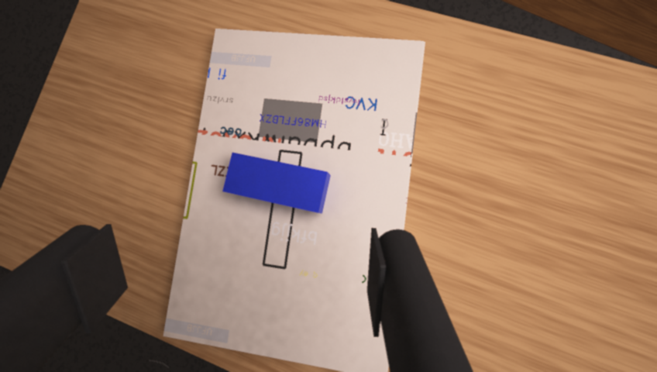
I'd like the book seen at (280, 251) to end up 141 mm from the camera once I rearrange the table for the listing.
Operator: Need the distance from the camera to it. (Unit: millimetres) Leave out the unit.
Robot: 206
